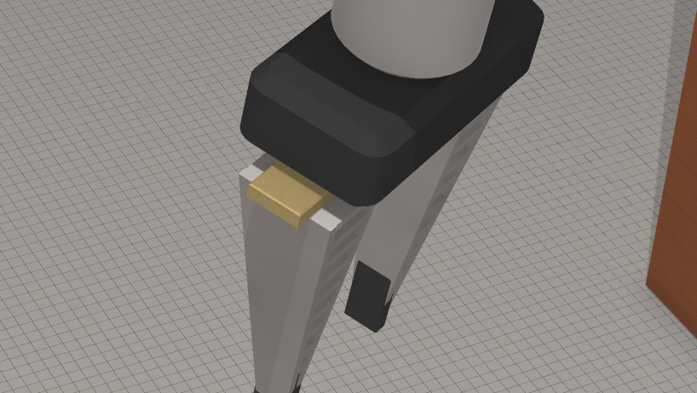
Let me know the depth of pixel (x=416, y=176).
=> About 85.1 centimetres.
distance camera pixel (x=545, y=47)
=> About 293.8 centimetres.
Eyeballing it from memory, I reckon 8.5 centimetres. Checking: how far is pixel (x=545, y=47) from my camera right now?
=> About 293.8 centimetres.
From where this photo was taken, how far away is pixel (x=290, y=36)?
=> About 291.8 centimetres.
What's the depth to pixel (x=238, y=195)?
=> About 267.3 centimetres.
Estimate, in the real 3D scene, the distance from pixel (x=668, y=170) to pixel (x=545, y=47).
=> About 46.9 centimetres.
